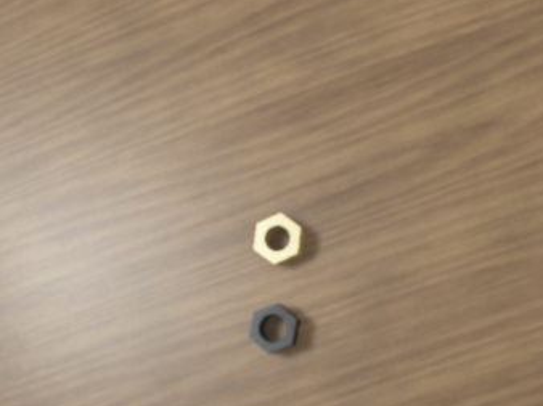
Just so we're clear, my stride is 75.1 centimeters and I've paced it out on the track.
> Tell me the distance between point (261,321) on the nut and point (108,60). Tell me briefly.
Roughly 20.5 centimeters.
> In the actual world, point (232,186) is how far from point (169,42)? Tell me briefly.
10.8 centimeters or so.
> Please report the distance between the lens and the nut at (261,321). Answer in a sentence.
The nut at (261,321) sits about 35.2 centimeters away.
